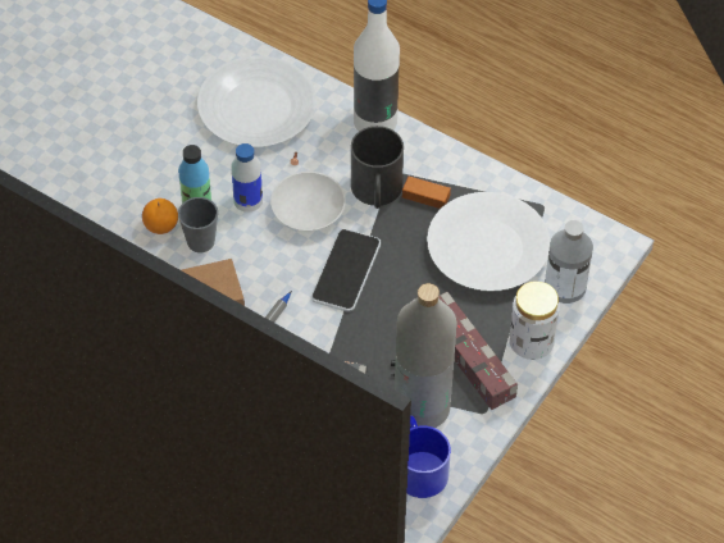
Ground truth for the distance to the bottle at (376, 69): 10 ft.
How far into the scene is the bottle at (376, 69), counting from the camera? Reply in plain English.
10 ft from the camera.
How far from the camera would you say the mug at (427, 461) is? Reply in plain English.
That's 9.3 ft.
